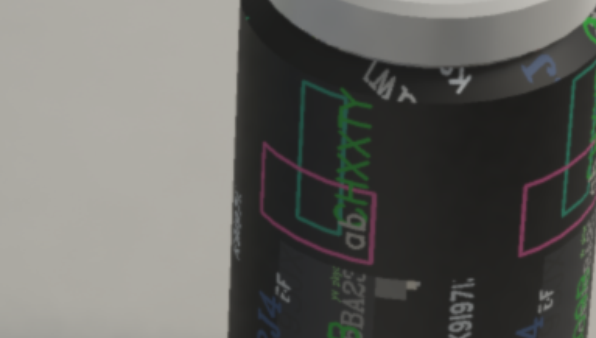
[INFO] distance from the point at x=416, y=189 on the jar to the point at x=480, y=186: 13 mm
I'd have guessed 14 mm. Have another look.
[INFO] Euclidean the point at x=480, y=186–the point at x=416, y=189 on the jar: 13 mm
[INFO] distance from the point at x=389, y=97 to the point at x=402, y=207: 26 mm
